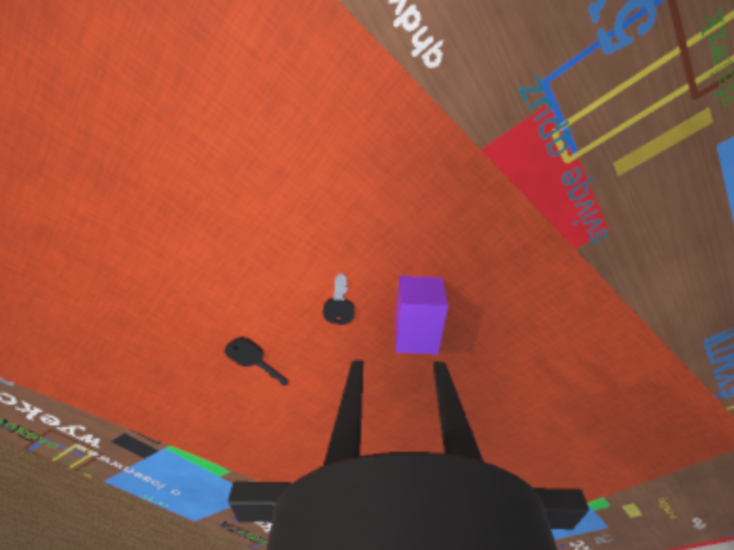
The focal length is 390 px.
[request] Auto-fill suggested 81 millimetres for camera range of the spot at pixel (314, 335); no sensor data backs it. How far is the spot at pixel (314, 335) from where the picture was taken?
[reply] 282 millimetres
